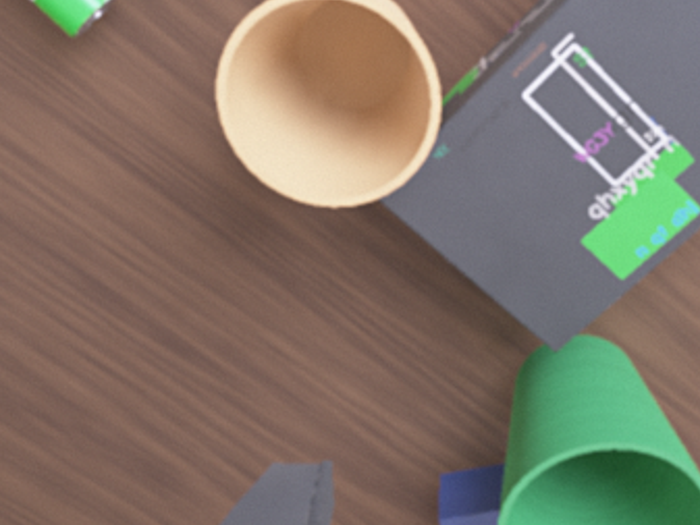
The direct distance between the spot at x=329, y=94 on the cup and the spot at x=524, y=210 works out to 10.2 cm.
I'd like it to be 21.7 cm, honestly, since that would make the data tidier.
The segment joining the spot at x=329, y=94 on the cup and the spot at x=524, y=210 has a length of 10.2 cm.
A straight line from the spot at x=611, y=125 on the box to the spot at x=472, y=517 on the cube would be 21.6 cm long.
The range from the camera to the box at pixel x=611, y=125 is 34.3 cm.
